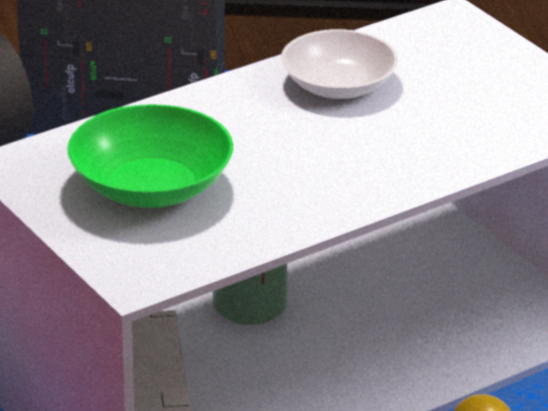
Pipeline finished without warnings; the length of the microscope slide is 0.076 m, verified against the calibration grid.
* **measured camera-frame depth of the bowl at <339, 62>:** 2.11 m
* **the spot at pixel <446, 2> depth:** 2.21 m
